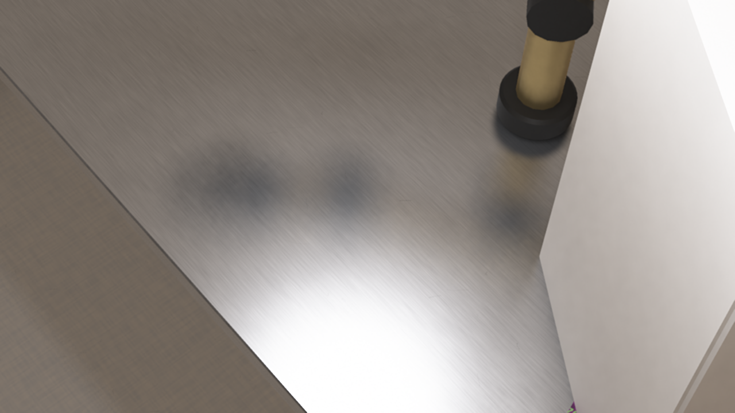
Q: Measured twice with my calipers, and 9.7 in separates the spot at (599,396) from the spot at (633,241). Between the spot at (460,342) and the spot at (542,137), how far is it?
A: 12.7 in.
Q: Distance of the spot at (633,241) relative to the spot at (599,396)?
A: 9.7 in.
